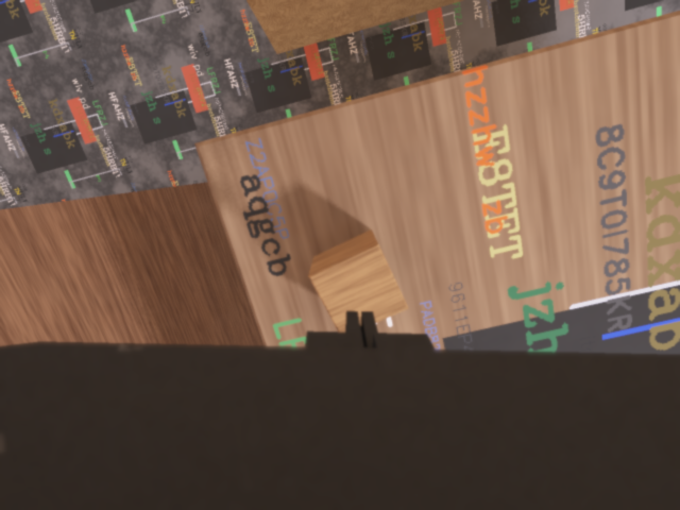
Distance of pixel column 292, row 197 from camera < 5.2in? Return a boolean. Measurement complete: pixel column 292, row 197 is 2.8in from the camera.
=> true
